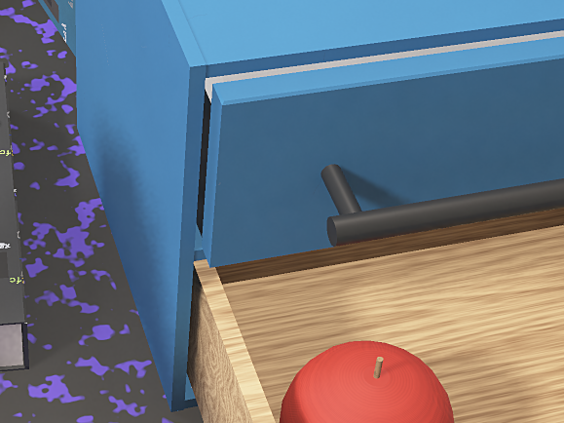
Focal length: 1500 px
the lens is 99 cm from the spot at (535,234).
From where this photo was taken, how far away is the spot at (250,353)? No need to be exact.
90 cm.
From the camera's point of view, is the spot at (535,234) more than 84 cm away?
Yes.
